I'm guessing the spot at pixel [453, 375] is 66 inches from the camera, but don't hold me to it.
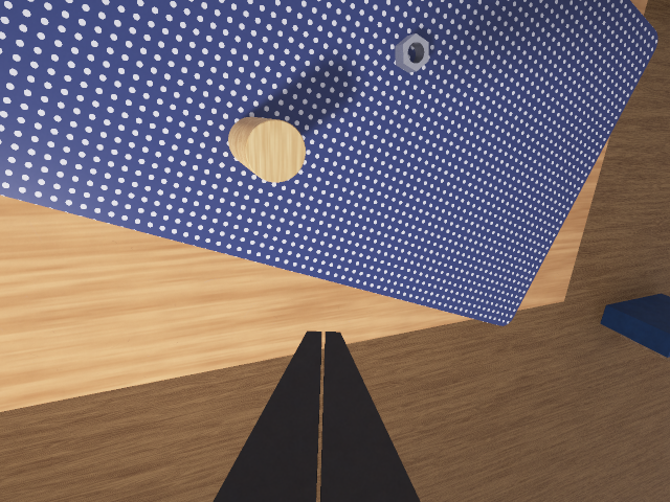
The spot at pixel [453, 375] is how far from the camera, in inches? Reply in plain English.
Maybe 76 inches.
